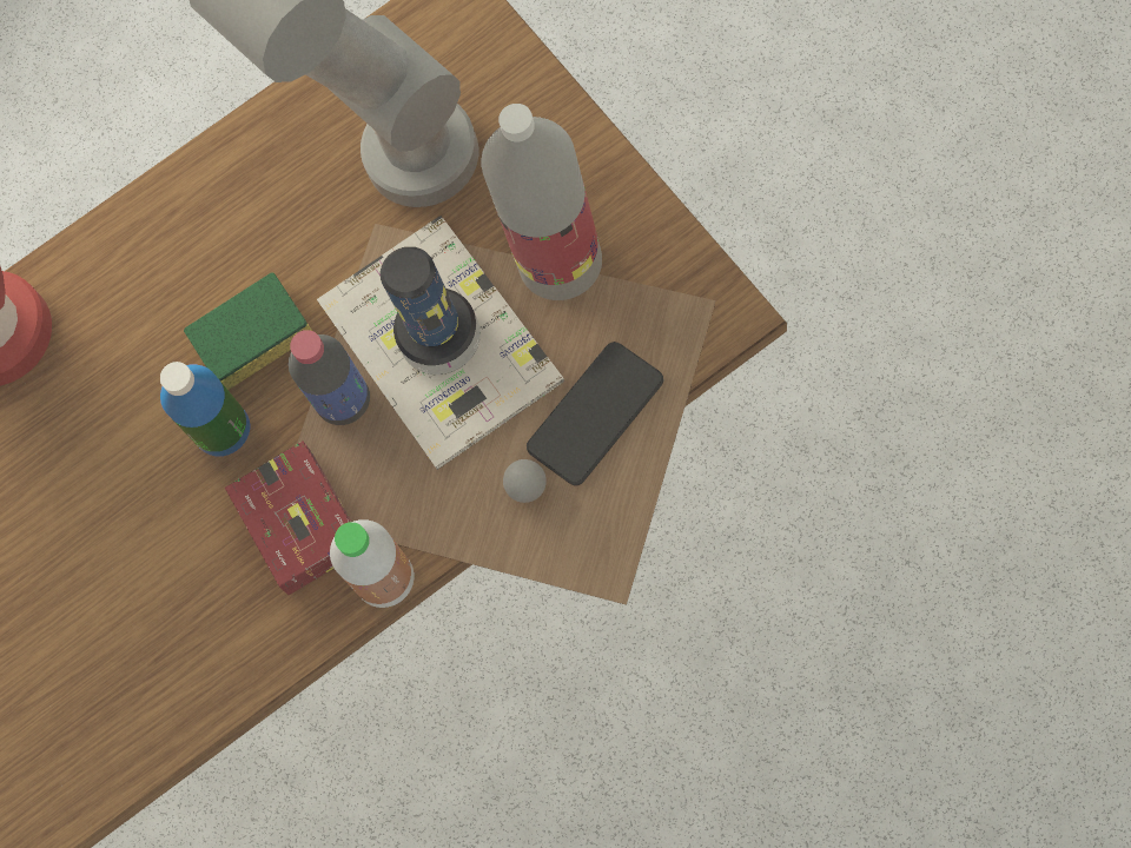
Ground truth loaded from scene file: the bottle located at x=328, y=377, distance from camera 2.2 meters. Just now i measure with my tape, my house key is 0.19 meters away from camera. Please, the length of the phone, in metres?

0.17

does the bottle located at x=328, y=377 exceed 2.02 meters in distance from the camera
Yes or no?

yes

